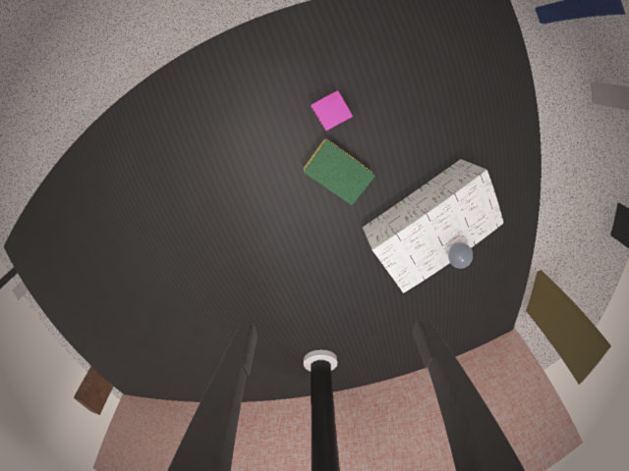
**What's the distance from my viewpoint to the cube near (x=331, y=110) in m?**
0.313m.

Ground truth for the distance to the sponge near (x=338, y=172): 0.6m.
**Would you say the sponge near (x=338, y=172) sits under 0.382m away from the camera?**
No.

